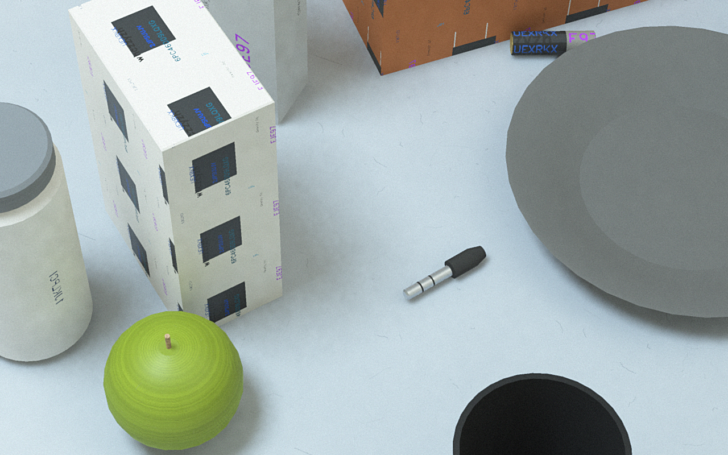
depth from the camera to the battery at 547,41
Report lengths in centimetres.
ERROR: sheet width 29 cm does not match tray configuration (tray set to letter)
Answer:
About 97.8 cm.
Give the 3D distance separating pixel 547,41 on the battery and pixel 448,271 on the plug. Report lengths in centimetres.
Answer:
Roughly 17.4 cm.
